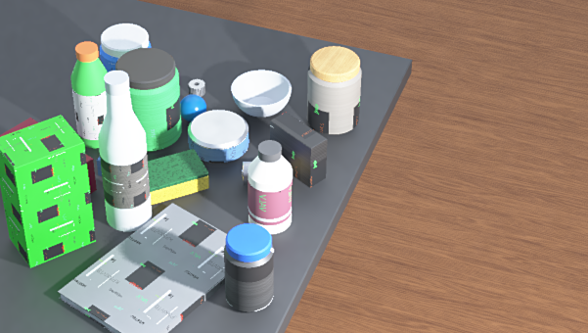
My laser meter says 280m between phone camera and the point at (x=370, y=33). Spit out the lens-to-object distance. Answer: It looks closer to 3.23m, so I'd double-check that 280m.
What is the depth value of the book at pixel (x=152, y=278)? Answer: About 1.72m.
